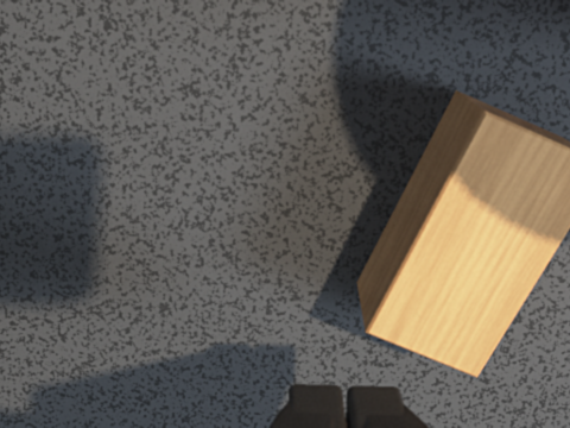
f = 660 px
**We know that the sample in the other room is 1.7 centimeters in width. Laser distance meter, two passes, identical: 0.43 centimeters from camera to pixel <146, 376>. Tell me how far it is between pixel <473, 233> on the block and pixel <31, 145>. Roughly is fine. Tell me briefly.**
10 centimeters

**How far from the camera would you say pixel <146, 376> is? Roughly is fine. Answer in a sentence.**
That 0.43 centimeters doesn't fit this picture. I'd estimate 18 centimeters.

